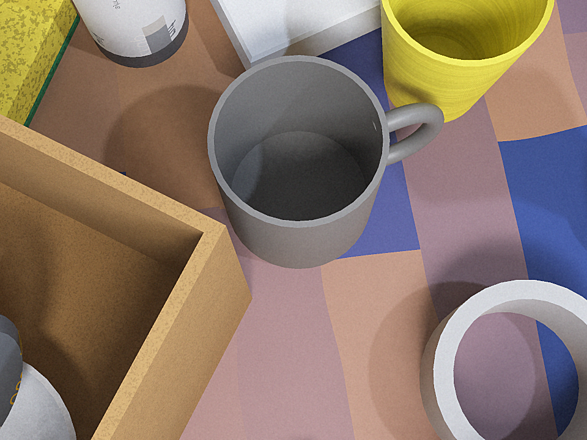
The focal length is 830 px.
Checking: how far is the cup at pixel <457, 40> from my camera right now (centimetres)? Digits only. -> 48.6
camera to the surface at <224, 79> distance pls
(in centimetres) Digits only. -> 48.8
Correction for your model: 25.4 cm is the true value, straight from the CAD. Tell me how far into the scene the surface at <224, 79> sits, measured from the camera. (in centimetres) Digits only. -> 25.4
